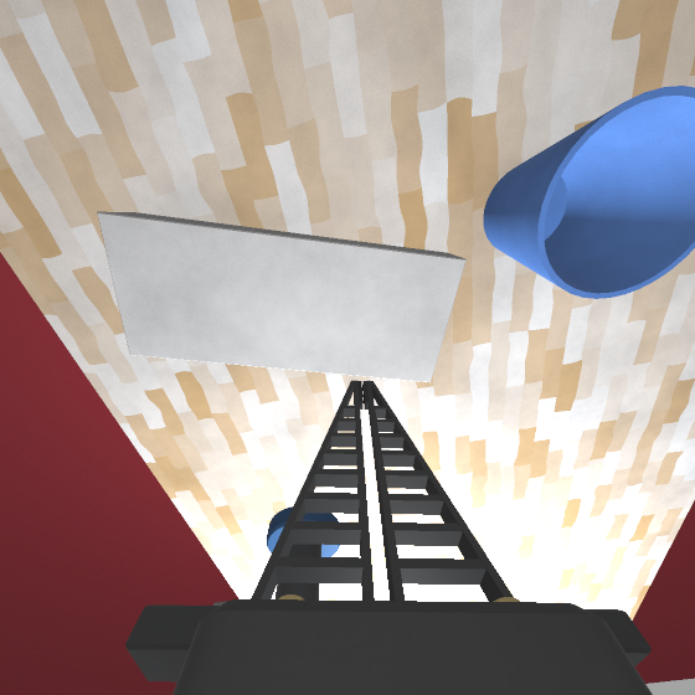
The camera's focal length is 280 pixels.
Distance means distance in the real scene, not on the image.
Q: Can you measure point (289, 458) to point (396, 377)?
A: ~0.163 m.
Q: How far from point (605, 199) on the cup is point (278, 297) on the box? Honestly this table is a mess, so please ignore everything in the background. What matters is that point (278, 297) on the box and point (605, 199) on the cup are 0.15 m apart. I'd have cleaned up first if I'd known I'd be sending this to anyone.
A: 0.15 m.
